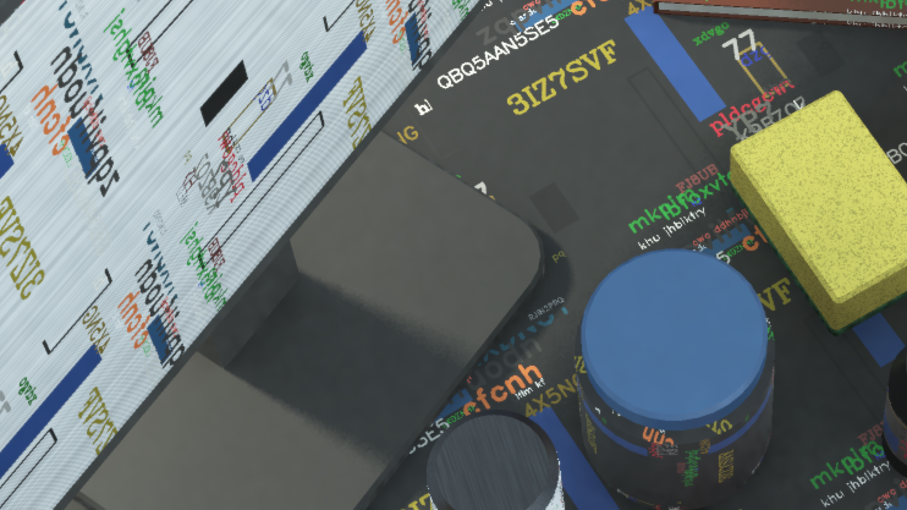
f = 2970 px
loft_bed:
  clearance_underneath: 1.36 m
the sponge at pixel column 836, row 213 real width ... 0.07 m
